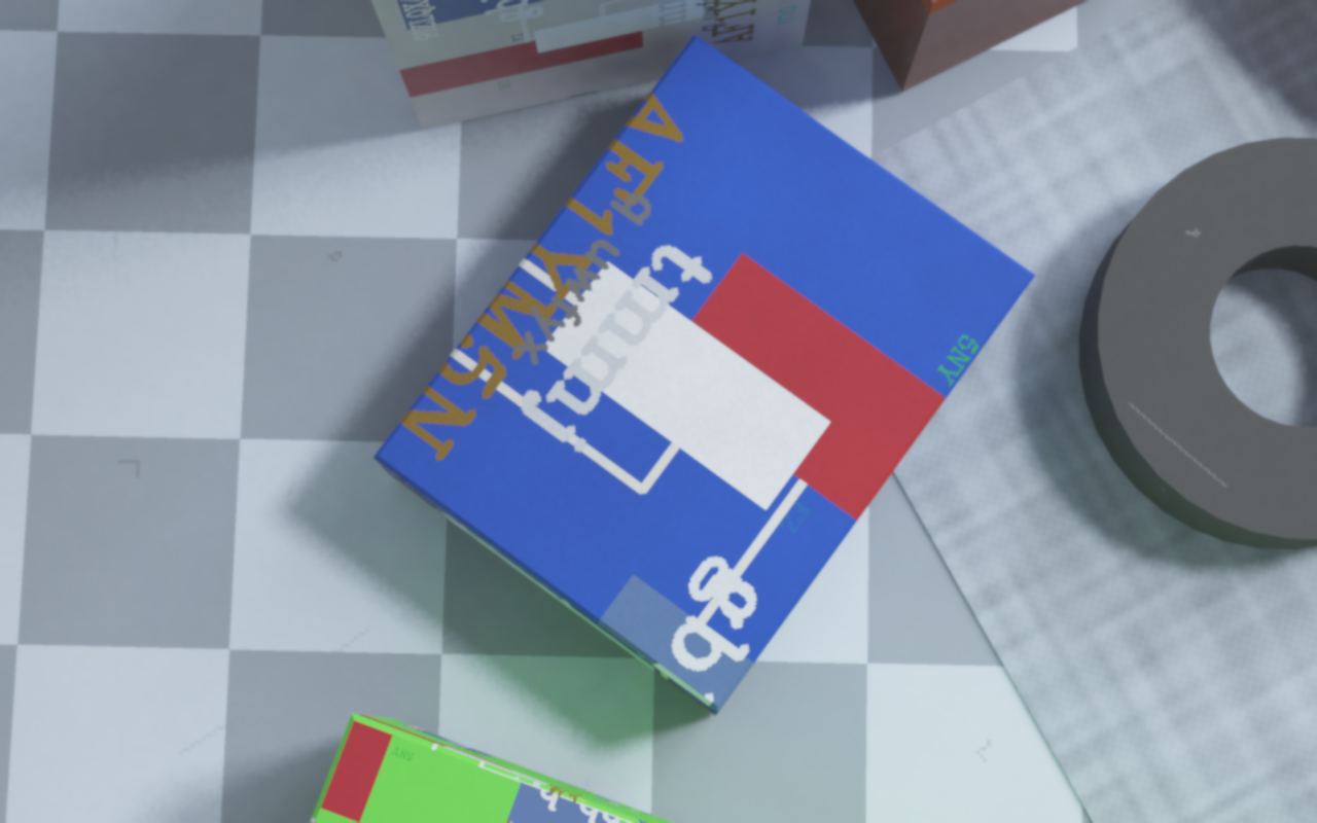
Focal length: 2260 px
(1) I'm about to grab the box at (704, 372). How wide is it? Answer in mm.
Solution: Something like 71 mm.
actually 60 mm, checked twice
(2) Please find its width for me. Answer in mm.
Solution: You said it's 60 mm.
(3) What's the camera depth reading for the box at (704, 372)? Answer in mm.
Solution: The camera is 319 mm from the box at (704, 372).
